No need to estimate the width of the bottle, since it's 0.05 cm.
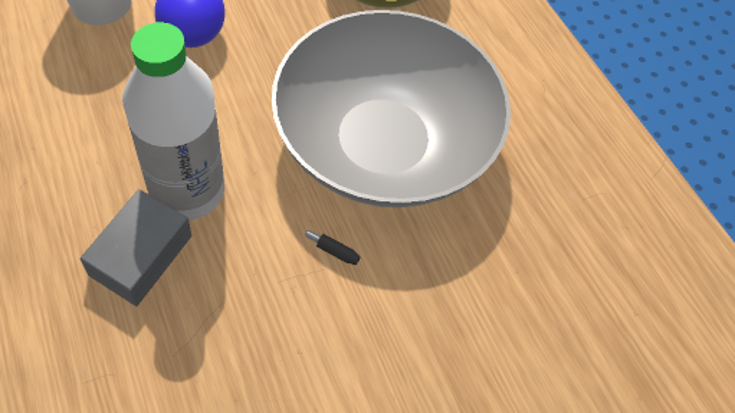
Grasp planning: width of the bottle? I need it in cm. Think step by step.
0.05 cm can't be right, so I'll go by the picture.
Distance: about 48.6 cm
Edge pixels: (131, 131), (215, 110)
Apparent size = sqrt((215 - 131)^2 + (131 - 110)^2) = 87 px
Focal length: about 790 px
Real size = distance * apparent size / focal length = 48.6 * 87 / 790 = 5.4 cm
